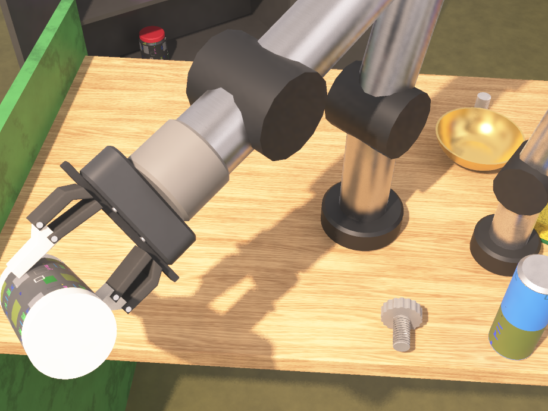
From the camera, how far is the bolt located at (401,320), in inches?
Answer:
Approx. 29.8 inches
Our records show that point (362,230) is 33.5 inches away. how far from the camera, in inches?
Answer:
33.5 inches
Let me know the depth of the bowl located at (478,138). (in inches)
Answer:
Approx. 40.4 inches
